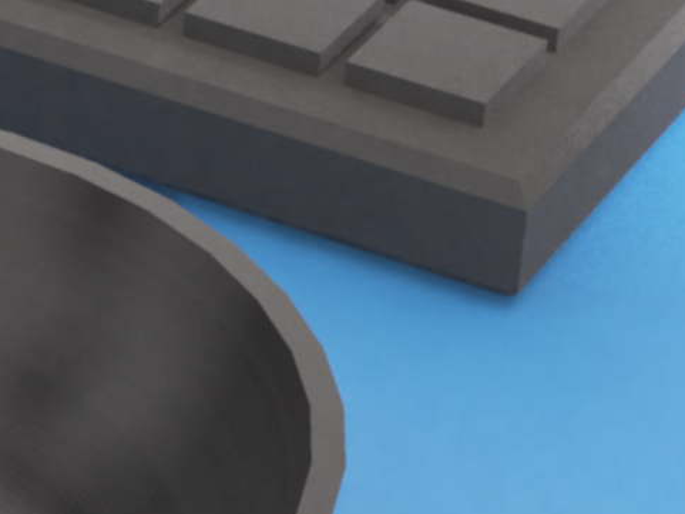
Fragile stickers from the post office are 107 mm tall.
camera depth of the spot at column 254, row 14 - 516 mm
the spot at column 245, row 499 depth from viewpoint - 434 mm
